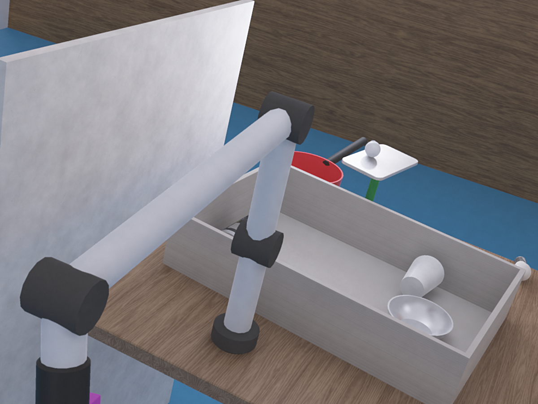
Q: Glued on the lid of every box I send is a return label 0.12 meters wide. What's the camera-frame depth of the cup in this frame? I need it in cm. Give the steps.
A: True span ≈ 6.7 cm
Opposite edges: (408, 269), (435, 286)
Span in pixels = √((435 - 408)² + (286 - 269)²) = 32 px
Focal length ≈ 790 px
Depth = focal length · true span / span in pixels = 790 · 6.7 / 32 = 165.4 cm
